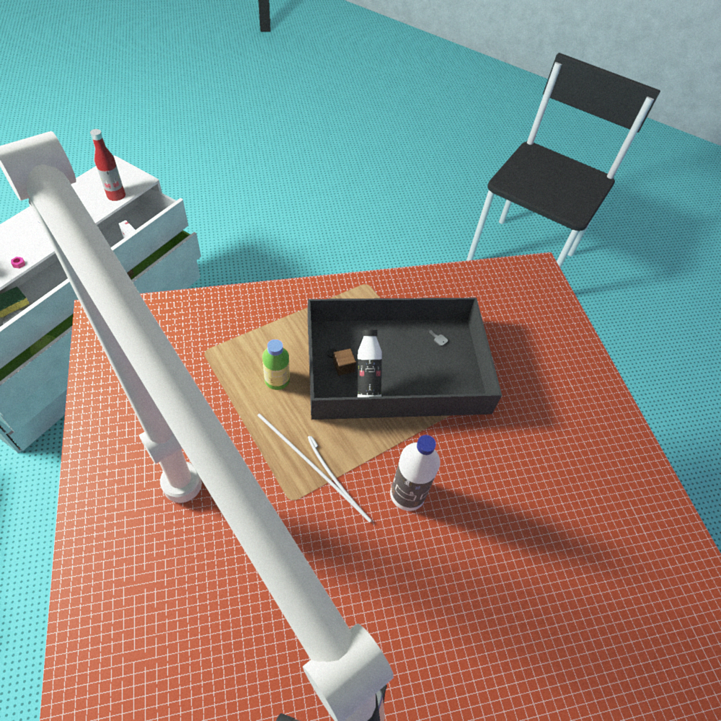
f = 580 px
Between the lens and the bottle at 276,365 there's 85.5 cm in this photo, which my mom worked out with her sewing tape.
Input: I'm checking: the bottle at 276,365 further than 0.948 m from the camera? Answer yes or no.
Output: No.
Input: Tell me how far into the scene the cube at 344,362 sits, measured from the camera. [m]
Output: 0.91 m.
